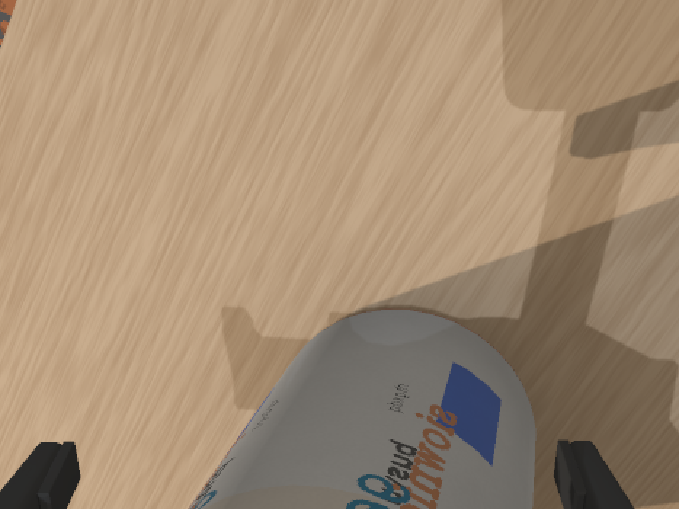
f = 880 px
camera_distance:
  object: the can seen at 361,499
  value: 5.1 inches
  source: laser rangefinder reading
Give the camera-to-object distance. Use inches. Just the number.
5.1
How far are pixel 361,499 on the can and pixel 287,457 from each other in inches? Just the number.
0.7
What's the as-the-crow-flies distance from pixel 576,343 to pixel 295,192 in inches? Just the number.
2.9
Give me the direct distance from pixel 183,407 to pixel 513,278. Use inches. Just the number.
3.7
